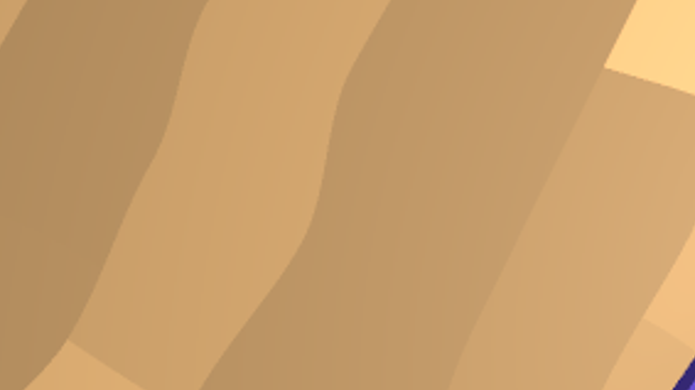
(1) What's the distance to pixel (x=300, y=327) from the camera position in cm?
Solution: Roughly 20.5 cm.
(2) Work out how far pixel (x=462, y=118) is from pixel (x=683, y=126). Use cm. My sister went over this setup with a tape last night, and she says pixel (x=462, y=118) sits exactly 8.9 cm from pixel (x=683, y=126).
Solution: 8.9 cm.
